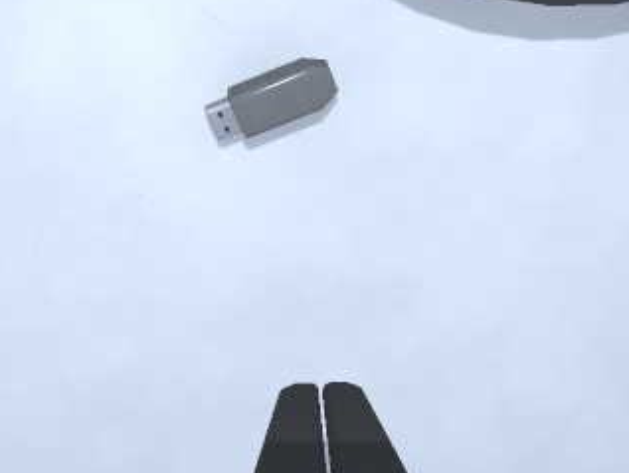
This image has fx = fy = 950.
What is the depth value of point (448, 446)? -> 33.9 cm.
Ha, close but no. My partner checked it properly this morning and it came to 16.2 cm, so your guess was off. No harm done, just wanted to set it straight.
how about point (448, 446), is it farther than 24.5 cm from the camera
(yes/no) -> No.
